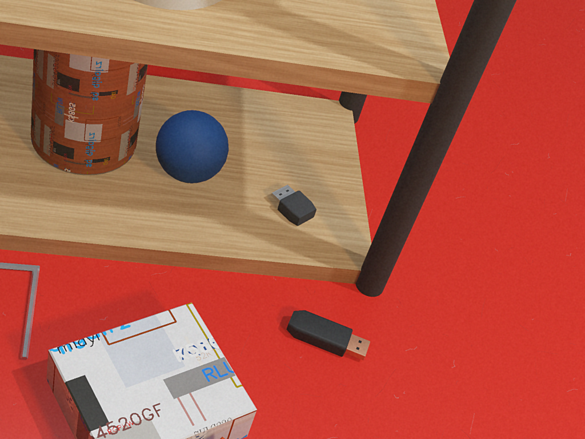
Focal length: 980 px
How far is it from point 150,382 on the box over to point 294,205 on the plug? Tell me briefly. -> About 16.6 cm apart.
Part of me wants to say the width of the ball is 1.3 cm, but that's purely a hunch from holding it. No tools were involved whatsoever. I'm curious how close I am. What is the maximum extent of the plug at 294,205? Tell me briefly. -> Maybe 2.8 cm.
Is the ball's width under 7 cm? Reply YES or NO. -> YES.
